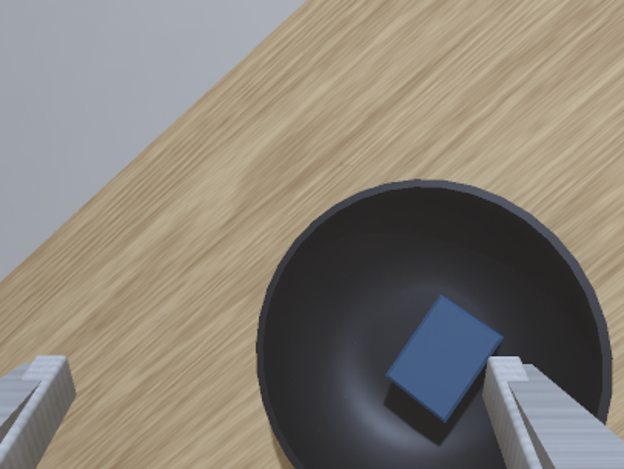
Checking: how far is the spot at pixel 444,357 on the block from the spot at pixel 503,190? approximately 0.077 metres
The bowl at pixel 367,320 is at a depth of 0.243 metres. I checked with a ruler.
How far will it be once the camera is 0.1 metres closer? 0.143 metres
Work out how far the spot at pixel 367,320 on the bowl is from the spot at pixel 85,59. approximately 0.224 metres
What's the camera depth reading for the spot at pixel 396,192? approximately 0.215 metres
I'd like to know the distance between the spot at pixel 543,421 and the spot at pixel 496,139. approximately 0.172 metres
